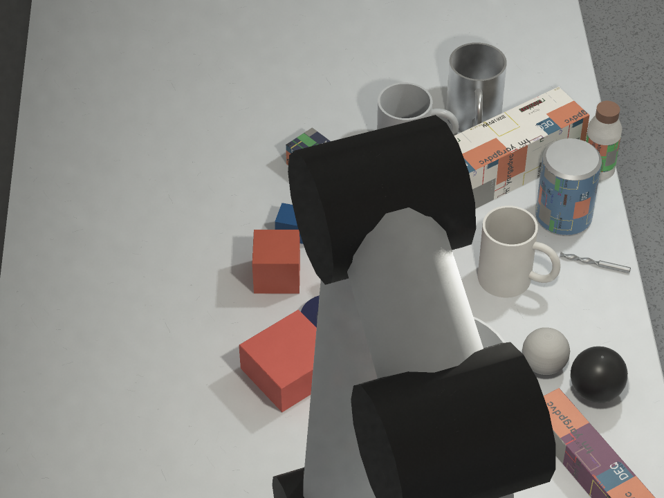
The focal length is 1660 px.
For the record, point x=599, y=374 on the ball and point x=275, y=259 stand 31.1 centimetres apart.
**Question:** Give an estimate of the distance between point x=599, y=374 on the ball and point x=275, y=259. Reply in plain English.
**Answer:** 31.1 centimetres

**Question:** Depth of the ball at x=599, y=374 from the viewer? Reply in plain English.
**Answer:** It's 142.3 centimetres away.

